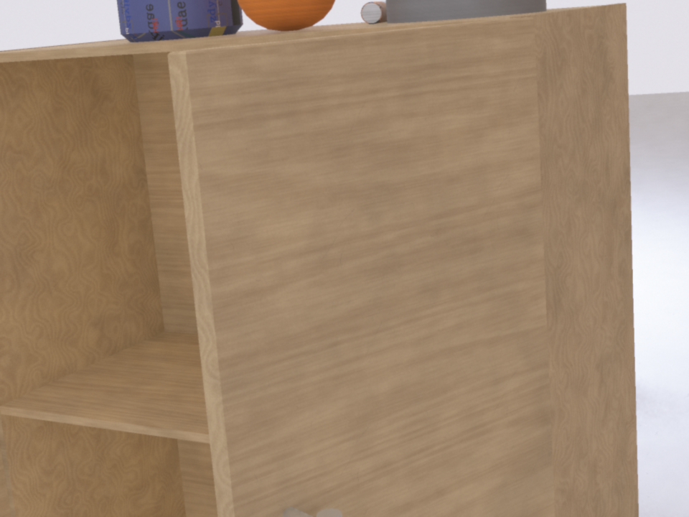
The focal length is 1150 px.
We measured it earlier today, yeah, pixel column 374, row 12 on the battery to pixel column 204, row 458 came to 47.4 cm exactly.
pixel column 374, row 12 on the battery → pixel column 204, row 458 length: 47.4 cm
